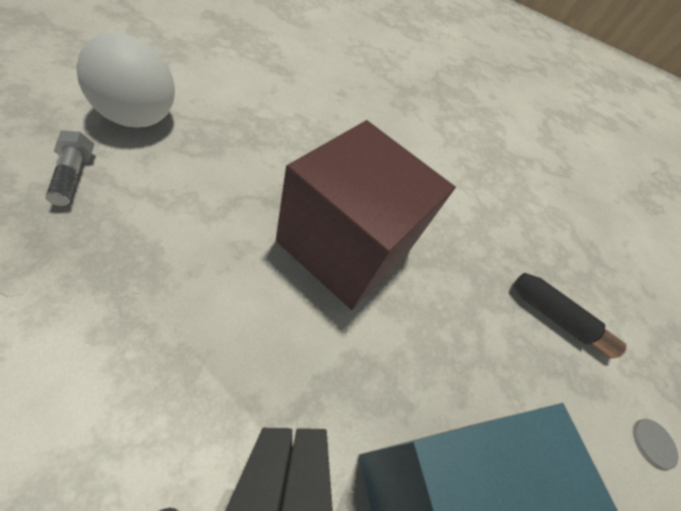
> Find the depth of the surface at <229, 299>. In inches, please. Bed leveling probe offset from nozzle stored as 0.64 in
roughly 6 in
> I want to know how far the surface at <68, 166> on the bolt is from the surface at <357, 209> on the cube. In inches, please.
roughly 5 in
